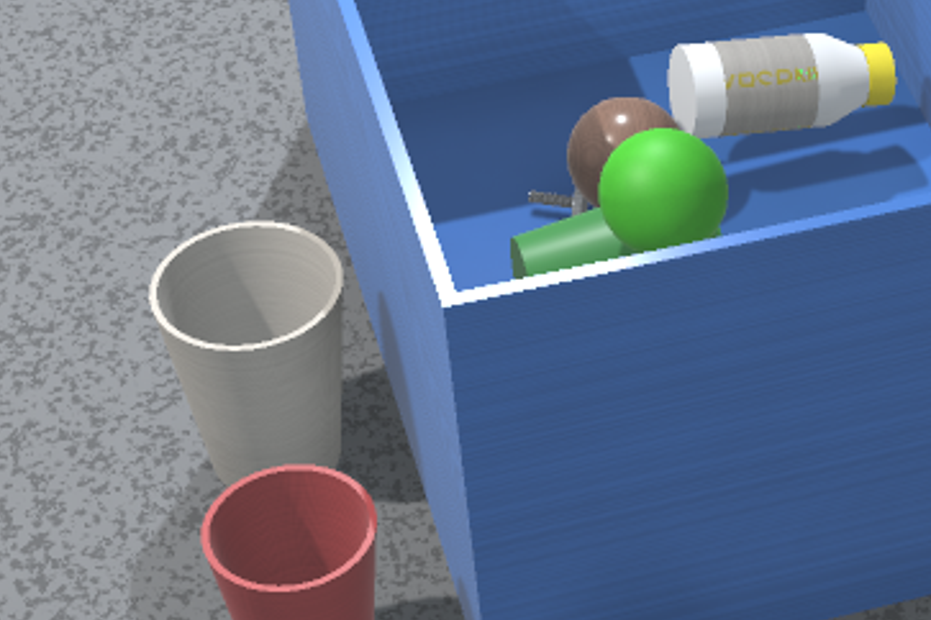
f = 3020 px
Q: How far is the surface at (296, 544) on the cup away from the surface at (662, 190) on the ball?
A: roughly 0.22 meters
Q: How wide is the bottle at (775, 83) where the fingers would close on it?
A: roughly 0.04 meters
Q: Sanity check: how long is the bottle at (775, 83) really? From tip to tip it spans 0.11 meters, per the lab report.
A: 0.11 meters end to end.
